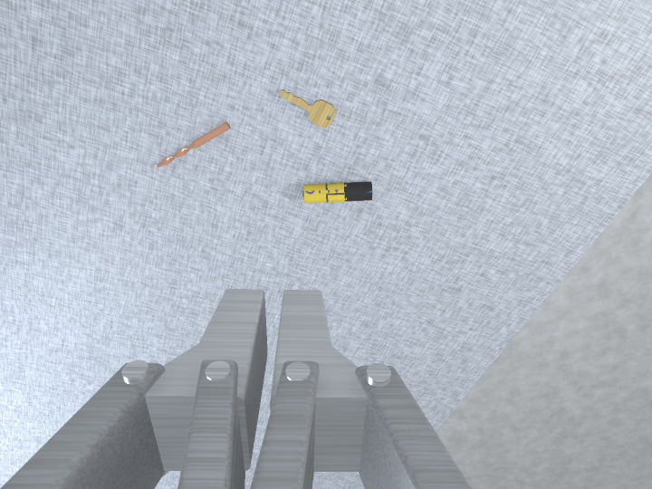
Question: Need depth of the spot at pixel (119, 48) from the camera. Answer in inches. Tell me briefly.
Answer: The spot at pixel (119, 48) has a depth from the camera of 13.9 in.

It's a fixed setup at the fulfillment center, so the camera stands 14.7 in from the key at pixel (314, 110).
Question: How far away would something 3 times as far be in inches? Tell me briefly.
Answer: That would be 44.1 in.

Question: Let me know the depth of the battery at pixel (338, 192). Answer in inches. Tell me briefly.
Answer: Along the camera's viewing axis, the battery at pixel (338, 192) is 15.7 in out.

